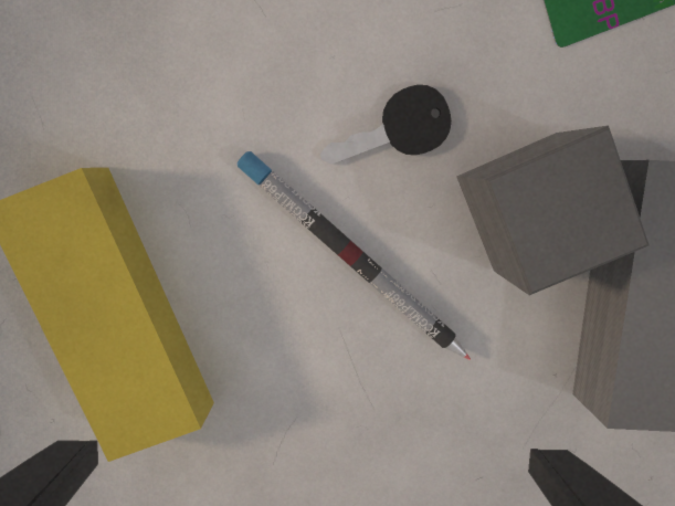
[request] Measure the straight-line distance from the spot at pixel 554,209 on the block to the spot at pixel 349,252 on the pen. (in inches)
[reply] 3.2 inches
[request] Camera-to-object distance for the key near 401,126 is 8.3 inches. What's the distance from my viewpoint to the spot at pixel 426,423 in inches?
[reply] 9.3 inches
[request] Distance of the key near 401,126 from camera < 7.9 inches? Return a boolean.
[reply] false
